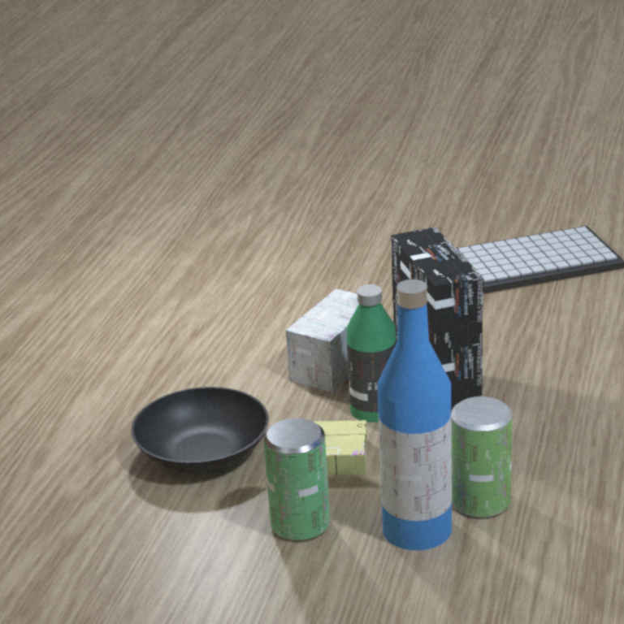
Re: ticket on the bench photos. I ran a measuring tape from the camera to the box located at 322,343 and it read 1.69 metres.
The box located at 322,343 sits 1.69 metres from the camera.
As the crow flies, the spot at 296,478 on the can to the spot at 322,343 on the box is 0.3 metres.
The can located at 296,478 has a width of 0.06 metres.
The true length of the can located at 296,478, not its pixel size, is 0.13 metres.
